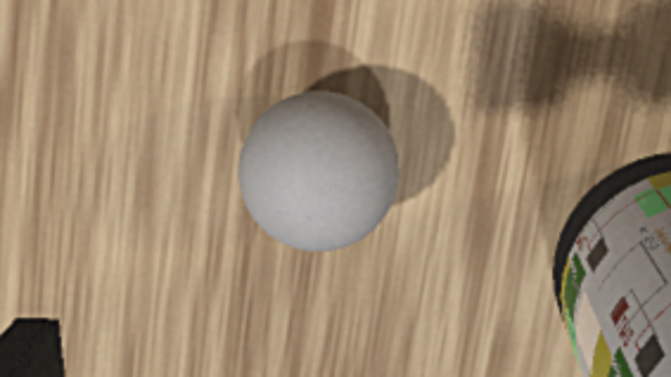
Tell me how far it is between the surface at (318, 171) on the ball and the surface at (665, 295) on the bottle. 8 cm
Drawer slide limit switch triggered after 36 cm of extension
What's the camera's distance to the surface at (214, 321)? 29 cm
